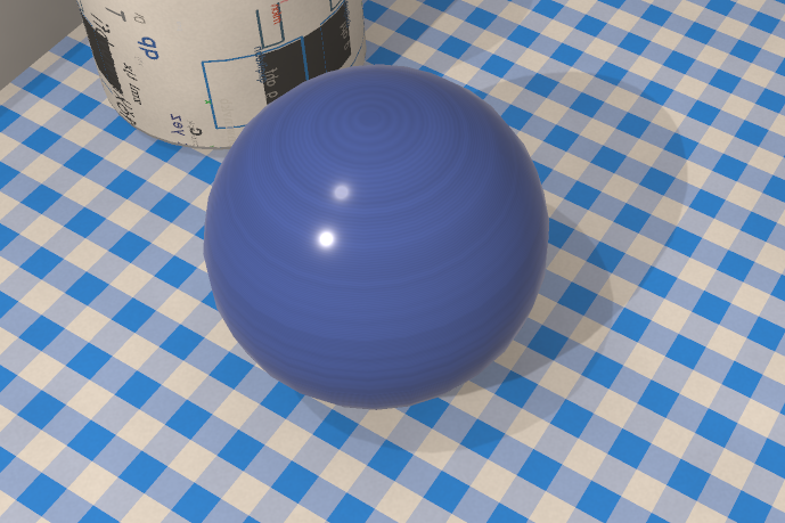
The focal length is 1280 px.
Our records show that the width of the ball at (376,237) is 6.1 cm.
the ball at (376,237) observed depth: 21.3 cm.
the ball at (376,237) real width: 6.1 cm.
